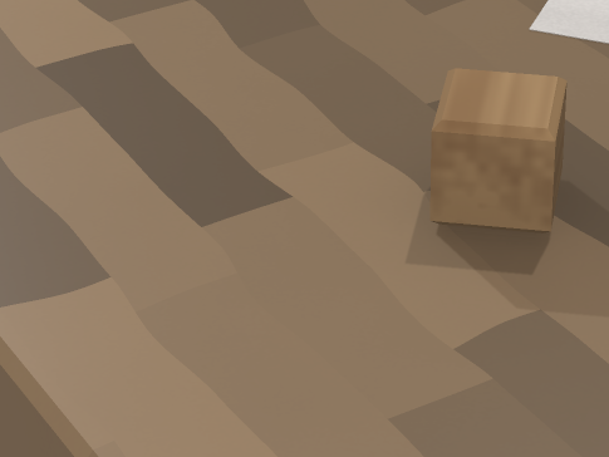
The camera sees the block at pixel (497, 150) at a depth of 37.2 cm.
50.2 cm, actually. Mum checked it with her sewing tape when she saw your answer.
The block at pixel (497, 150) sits 50.2 cm from the camera.
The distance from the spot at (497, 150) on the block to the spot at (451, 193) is 1.6 cm.
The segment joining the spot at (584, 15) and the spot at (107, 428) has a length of 20.3 cm.
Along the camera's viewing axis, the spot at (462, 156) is 50.5 cm out.
